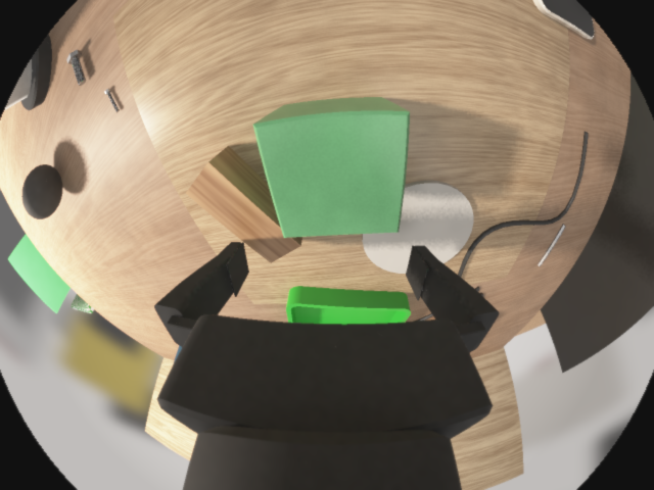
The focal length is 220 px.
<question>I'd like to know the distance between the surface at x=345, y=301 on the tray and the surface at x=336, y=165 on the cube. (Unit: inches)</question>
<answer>Close to 6.1 inches.</answer>
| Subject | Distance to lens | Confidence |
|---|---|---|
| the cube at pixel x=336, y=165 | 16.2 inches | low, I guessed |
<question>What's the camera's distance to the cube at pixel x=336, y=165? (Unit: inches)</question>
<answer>About 2.9 inches.</answer>
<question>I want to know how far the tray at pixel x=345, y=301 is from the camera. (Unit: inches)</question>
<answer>8.1 inches or so.</answer>
